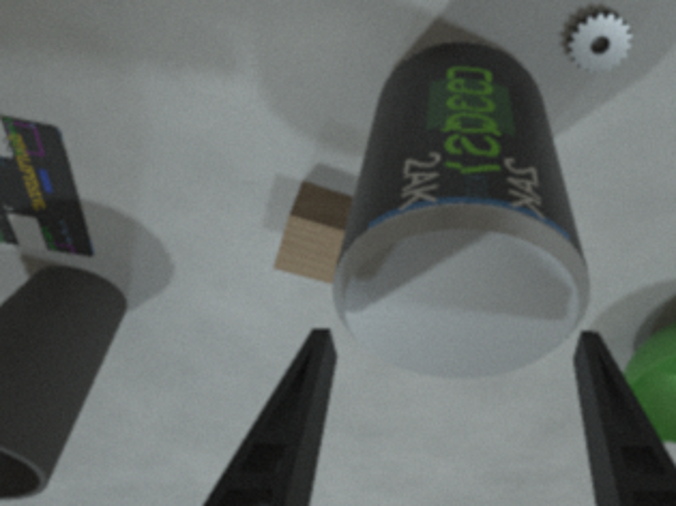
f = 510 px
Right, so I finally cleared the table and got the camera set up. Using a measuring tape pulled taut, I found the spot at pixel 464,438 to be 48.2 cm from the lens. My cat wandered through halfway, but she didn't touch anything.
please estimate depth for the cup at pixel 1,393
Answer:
About 31.5 cm
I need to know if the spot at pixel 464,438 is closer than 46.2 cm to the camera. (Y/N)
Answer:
N
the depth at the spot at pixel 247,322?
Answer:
About 39.9 cm
